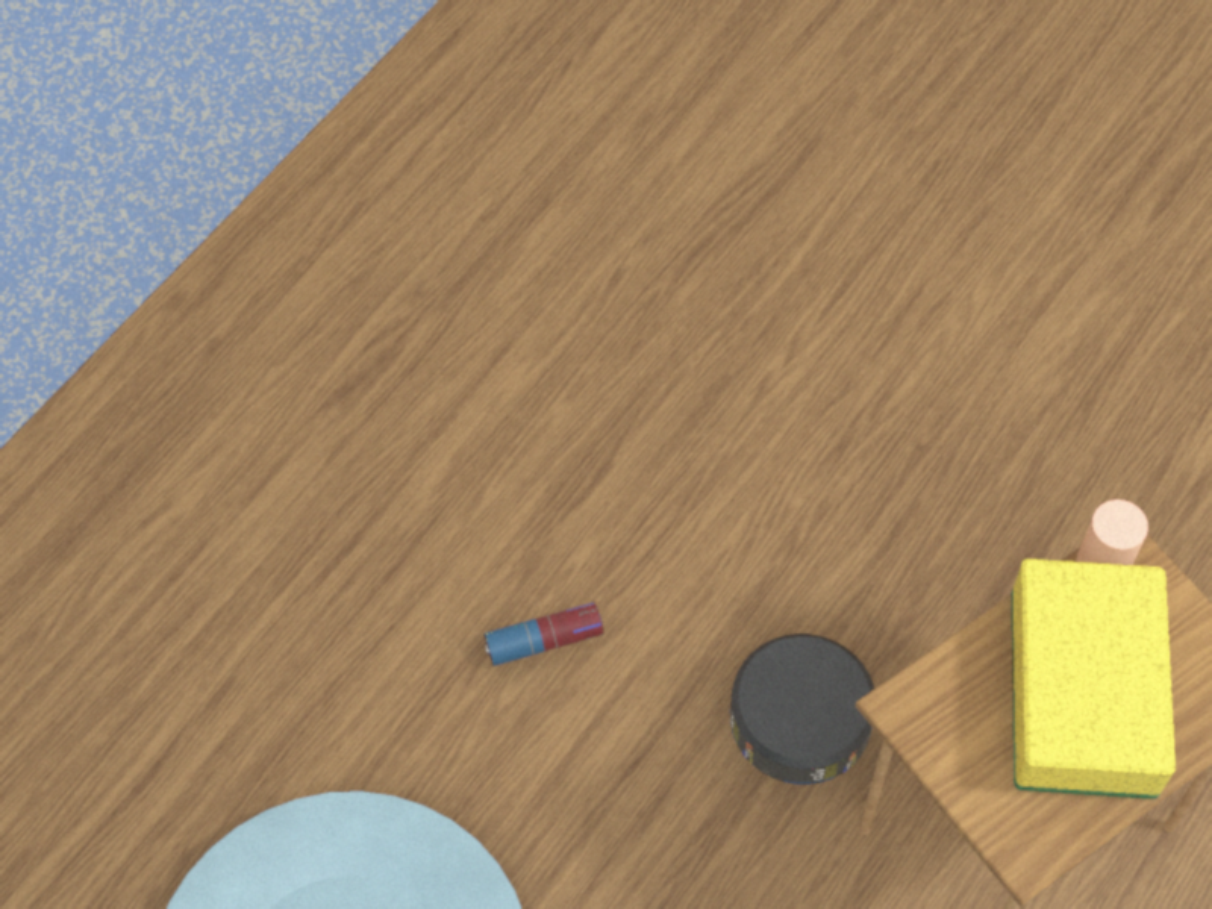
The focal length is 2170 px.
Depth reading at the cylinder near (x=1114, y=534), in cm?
around 107.9 centimeters

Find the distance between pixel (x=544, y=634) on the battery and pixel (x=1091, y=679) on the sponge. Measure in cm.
around 37.3 centimeters

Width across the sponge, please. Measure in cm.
around 7.5 centimeters

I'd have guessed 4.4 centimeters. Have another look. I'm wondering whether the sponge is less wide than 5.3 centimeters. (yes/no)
no

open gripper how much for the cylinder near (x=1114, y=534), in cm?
around 2.6 centimeters

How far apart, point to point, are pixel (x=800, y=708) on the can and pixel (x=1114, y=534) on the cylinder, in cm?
around 25.6 centimeters

